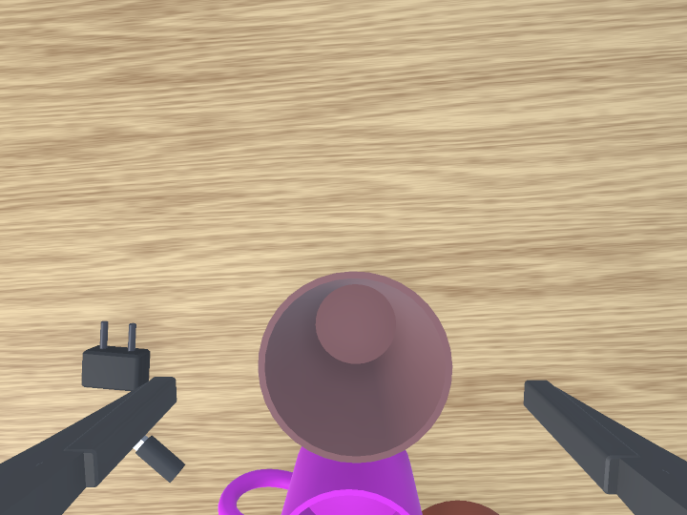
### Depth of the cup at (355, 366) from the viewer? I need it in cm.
25.3

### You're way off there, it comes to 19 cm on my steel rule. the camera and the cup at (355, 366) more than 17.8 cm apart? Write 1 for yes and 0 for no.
1

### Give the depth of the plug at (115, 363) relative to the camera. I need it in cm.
18.8

